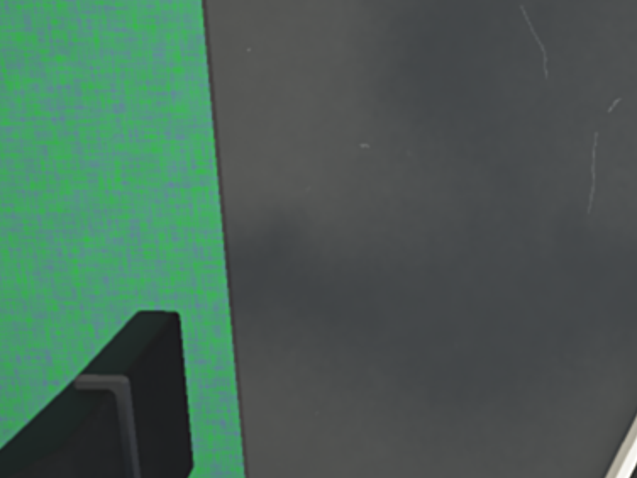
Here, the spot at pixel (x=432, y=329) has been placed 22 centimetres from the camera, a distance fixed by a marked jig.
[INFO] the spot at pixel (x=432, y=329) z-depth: 22 centimetres.
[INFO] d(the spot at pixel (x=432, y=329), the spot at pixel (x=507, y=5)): 10.6 centimetres.
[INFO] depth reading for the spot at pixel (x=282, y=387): 23.7 centimetres.
